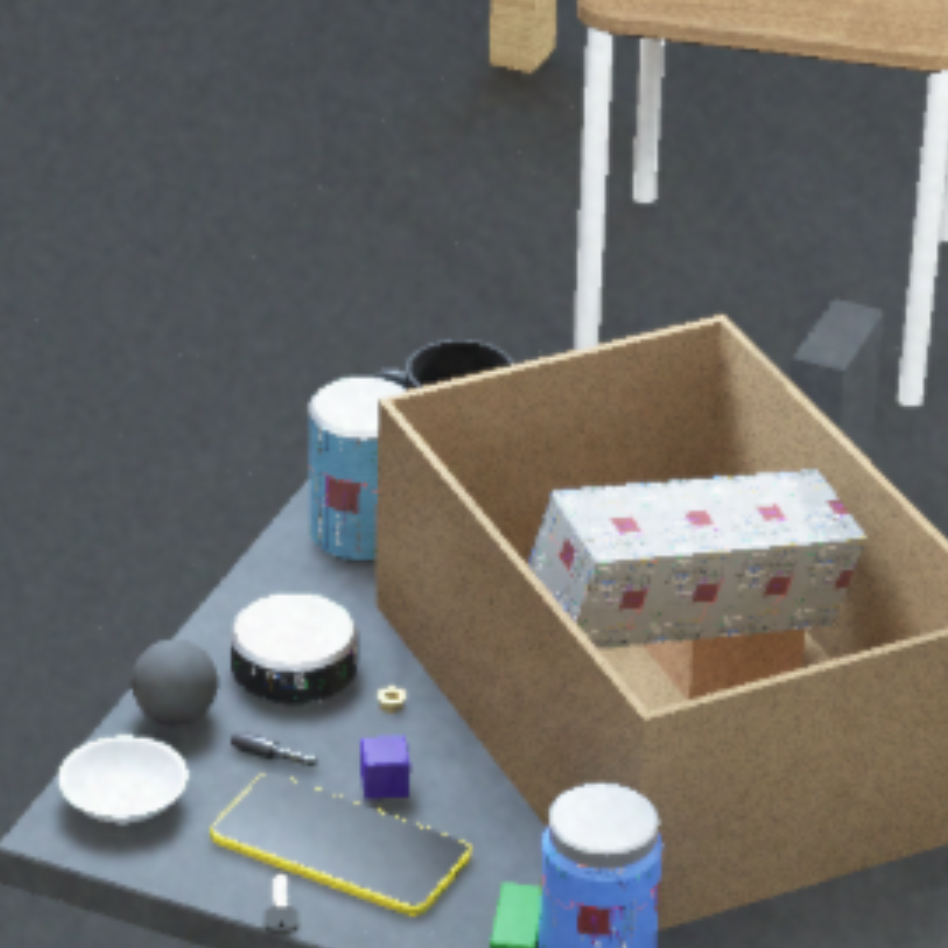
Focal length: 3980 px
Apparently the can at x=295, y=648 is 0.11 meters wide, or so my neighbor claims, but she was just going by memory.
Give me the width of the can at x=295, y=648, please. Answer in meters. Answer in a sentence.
The physical width of the can at x=295, y=648 comes out to 0.08 meters.

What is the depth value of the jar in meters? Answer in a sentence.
The depth at the jar is 2.34 meters.

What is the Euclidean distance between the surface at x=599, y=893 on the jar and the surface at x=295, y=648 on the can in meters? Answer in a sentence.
From the surface at x=599, y=893 on the jar to the surface at x=295, y=648 on the can it is 0.37 meters.

